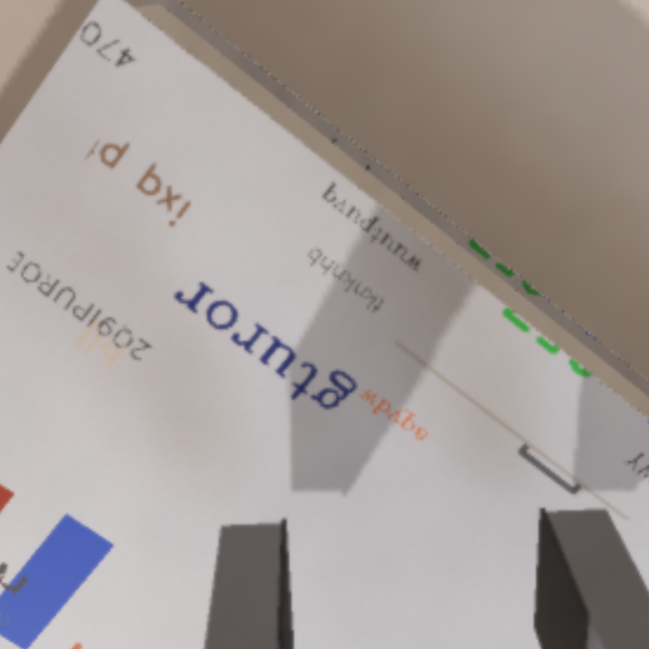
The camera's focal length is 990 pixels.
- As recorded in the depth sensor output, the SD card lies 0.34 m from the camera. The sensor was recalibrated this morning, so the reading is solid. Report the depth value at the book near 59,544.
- Approximately 0.133 m.
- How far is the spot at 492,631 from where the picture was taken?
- Approximately 0.137 m.
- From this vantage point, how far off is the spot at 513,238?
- Approximately 0.154 m.
